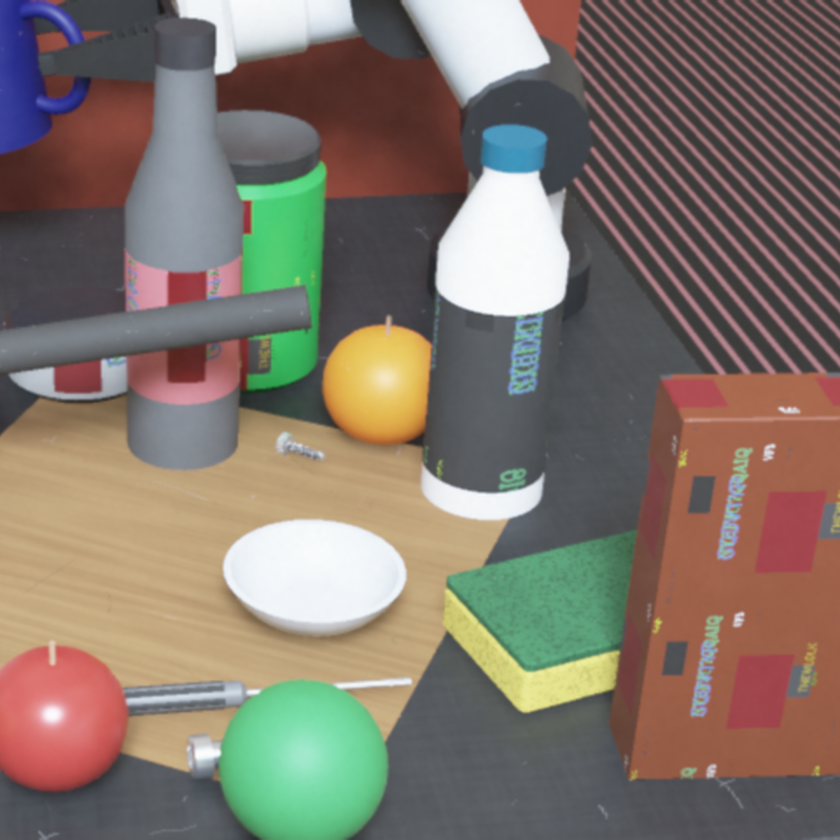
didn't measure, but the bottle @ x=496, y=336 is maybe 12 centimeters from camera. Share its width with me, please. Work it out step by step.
Distance from the camera ≈ 95.0 cm
Edge pixels: (435, 315), (559, 328)
Size in pixels = √((559 - 435)² + (328 - 315)²) = 125 px
Focal length ≈ 1950 px
Physical size = distance from the camera · size in pixels / focal length = 95.0 · 125 / 1950 = 6.1 cm
